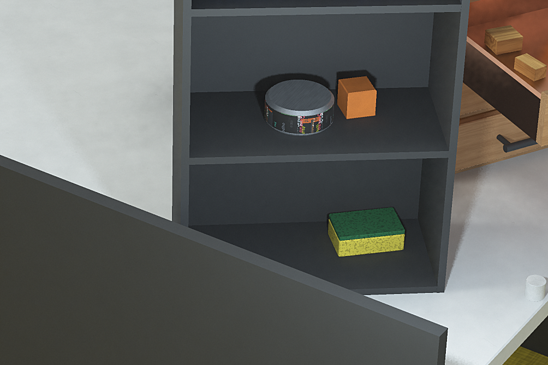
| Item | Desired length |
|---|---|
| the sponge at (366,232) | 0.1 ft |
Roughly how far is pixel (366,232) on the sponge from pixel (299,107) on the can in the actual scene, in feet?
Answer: ~0.7 ft
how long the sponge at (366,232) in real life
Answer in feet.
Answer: ~0.3 ft
